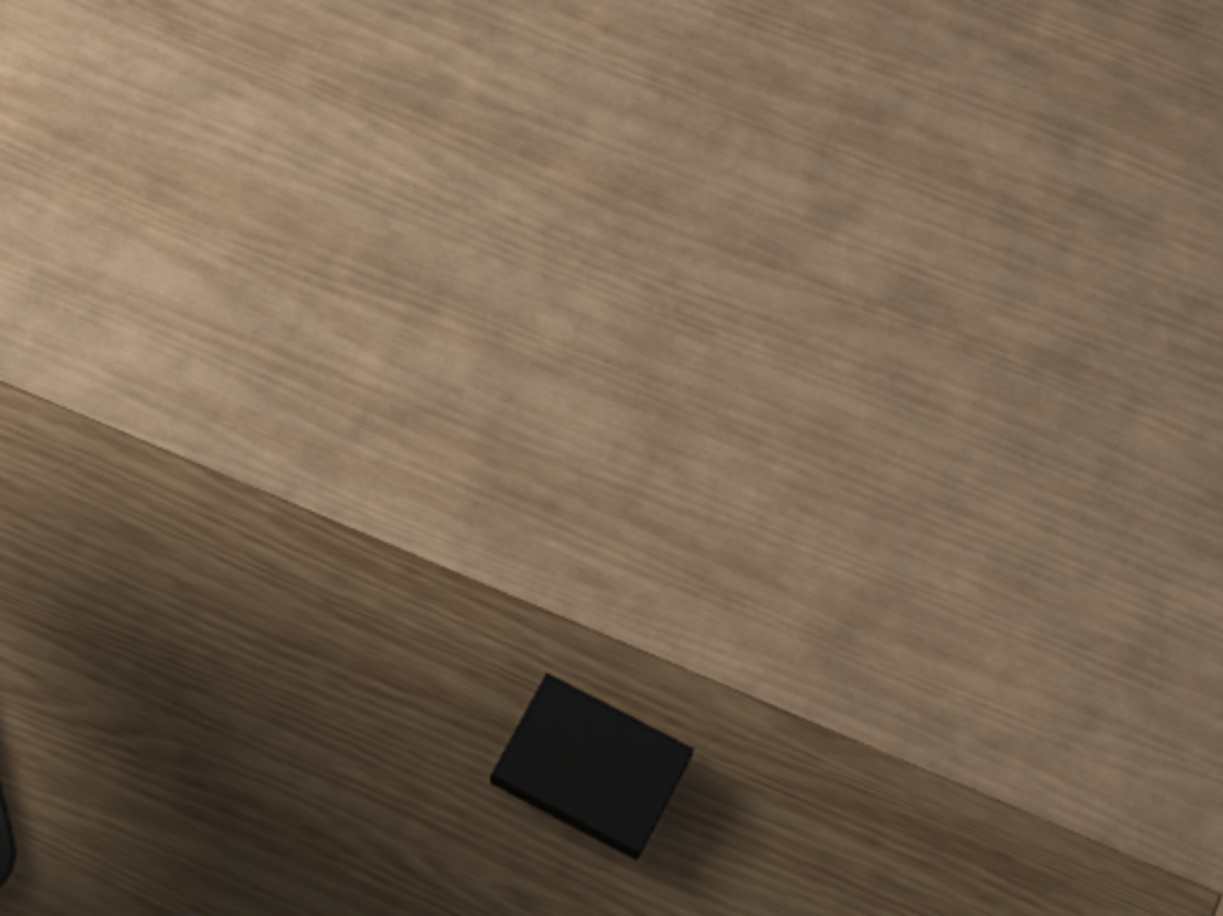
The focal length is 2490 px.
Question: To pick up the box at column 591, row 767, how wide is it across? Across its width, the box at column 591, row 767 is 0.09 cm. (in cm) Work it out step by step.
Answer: 0.09 cm can't be right, so I'll go by the picture.
Depth: about 135.1 cm
Edges: (518, 727), (665, 804)
Size in pixels = sqrt((665 - 518)^2 + (804 - 727)^2) = 166 px
Real size = depth * size in pixels / focal length = 135.1 * 166 / 2490 = 9.0 cm
